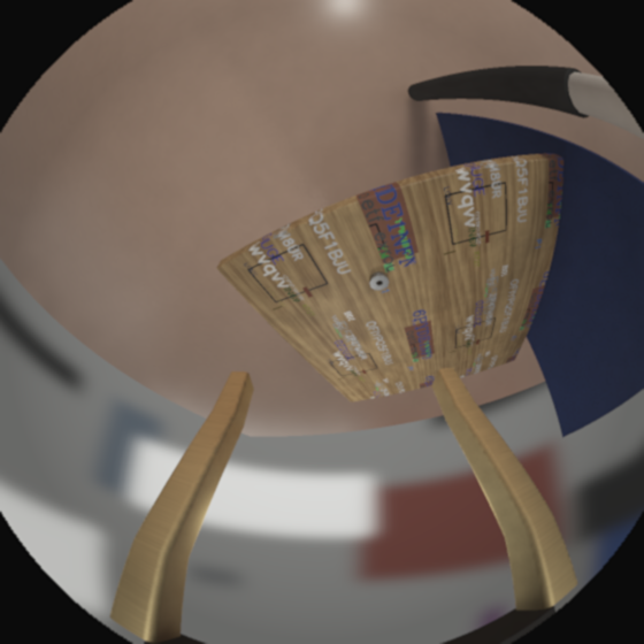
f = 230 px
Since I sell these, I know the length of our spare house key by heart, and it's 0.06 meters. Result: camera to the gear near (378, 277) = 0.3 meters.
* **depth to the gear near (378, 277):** 0.3 meters
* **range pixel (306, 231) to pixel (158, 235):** 1.07 meters
